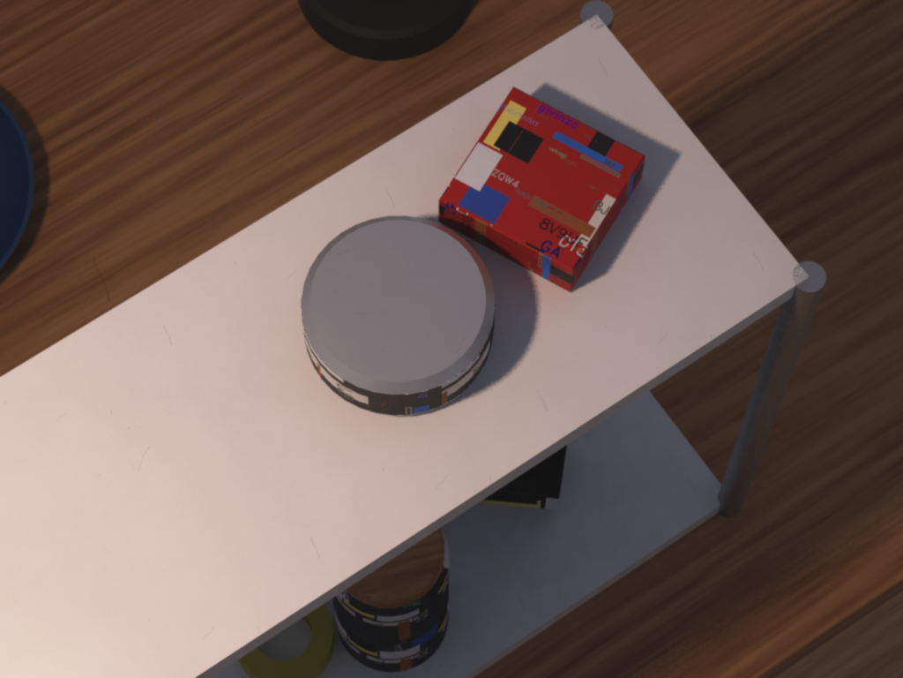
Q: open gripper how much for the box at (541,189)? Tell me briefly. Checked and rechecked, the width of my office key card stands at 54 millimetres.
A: 71 millimetres wide.
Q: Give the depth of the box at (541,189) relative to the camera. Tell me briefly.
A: Maybe 1088 millimetres.
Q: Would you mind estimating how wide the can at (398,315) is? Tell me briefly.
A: I'd say 84 millimetres.
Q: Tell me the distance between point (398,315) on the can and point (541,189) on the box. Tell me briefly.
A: Just about 93 millimetres.
